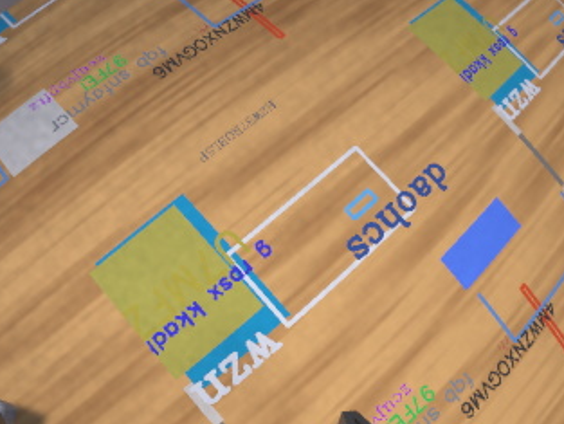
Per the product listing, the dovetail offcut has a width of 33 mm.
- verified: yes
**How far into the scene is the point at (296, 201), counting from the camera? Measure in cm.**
About 19.5 cm.

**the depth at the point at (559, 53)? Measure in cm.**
About 24.8 cm.

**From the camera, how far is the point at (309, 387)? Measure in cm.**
About 17.2 cm.

